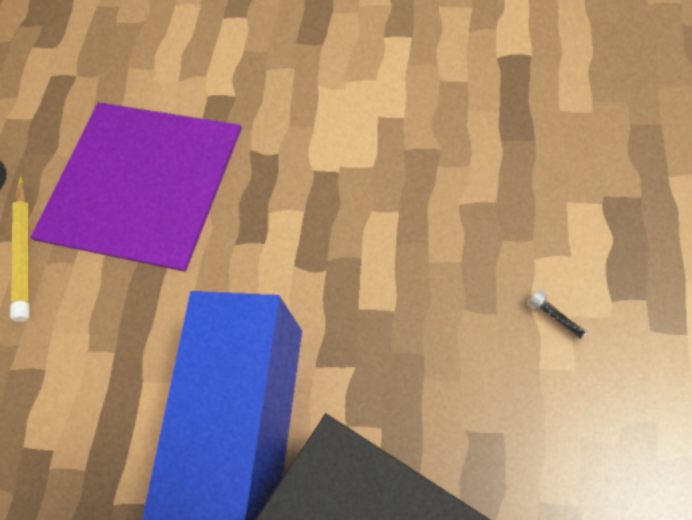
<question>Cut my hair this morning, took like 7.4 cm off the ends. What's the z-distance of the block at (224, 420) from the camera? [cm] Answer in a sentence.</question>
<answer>Relative to the camera, the block at (224, 420) sits at a depth of 27.2 cm.</answer>
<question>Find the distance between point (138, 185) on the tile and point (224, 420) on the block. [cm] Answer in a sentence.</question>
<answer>Point (138, 185) on the tile and point (224, 420) on the block are 18.2 cm apart.</answer>
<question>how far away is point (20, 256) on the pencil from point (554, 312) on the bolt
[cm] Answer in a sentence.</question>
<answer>The Euclidean distance from point (554, 312) on the bolt to point (20, 256) on the pencil measures 30.6 cm.</answer>
